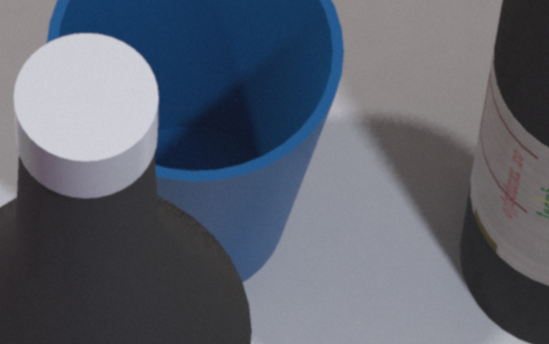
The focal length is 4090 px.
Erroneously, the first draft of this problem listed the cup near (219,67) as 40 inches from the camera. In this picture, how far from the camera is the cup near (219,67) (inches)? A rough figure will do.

45 inches

